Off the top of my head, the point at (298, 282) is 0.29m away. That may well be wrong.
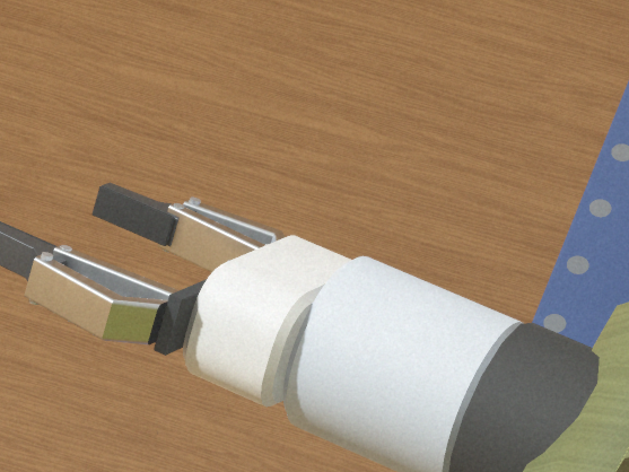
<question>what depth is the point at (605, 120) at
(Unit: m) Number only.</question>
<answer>2.8</answer>
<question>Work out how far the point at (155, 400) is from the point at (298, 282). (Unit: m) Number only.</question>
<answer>1.39</answer>
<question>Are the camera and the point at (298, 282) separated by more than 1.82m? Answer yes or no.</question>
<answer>no</answer>
